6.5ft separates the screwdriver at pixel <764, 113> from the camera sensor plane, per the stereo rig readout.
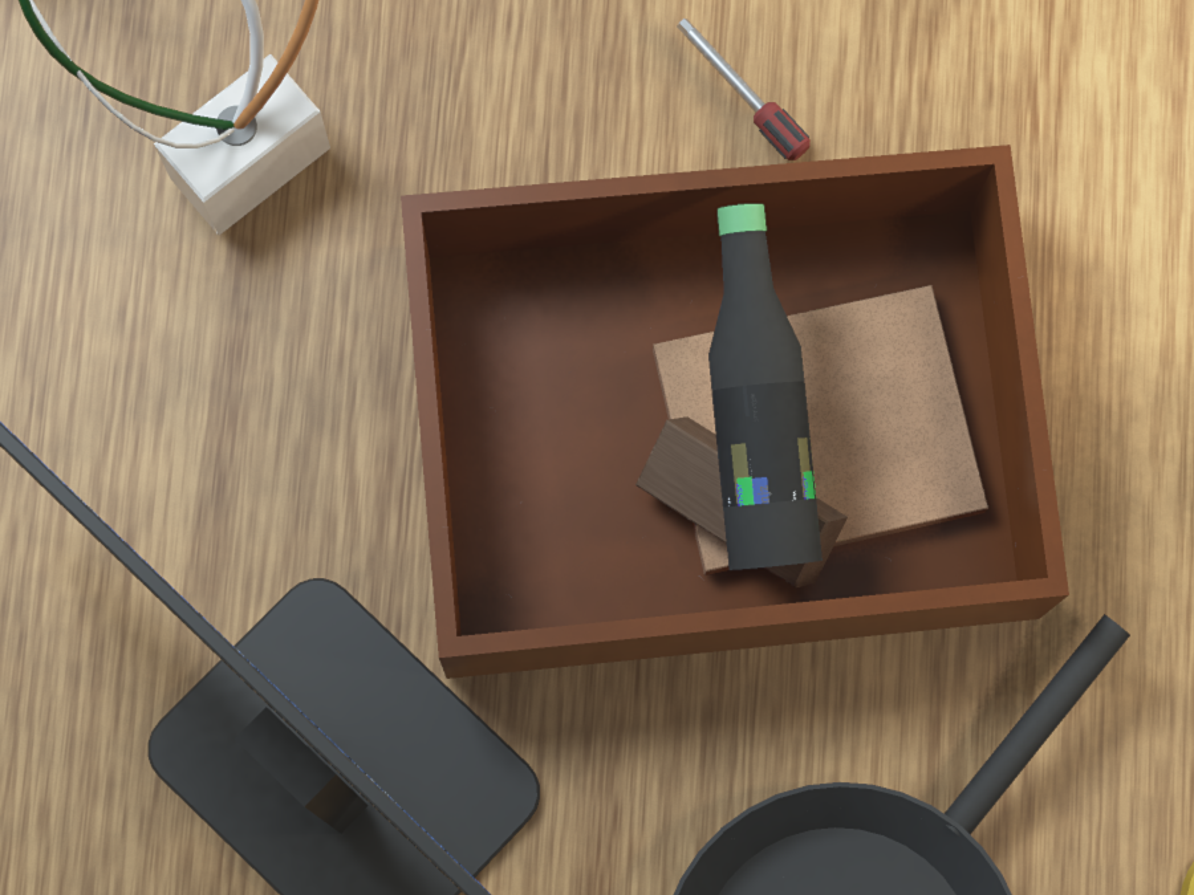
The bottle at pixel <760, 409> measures 0.2ft across.
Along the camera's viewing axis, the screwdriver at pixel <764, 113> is 6.5ft out.
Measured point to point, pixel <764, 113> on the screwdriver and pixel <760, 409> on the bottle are 0.9ft apart.
